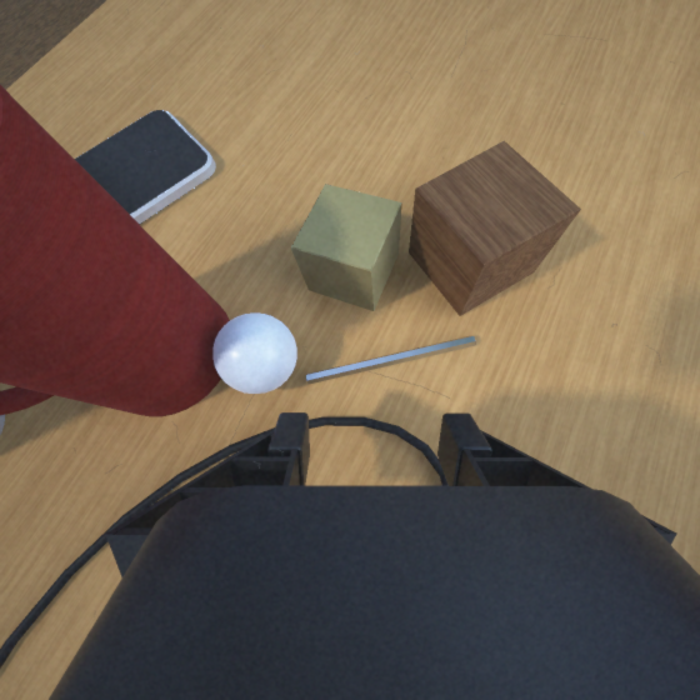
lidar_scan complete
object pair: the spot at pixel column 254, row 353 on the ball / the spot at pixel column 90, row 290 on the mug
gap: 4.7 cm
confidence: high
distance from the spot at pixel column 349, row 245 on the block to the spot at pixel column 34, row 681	18.1 cm
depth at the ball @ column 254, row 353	11.2 cm
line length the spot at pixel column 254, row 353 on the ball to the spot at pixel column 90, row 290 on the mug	4.7 cm
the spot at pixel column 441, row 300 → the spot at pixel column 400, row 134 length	10.2 cm
